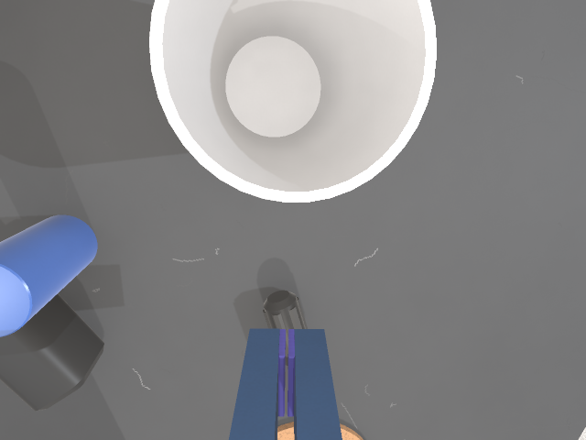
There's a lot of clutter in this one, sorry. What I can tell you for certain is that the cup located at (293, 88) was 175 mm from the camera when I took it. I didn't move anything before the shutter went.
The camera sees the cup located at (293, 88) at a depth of 175 mm.
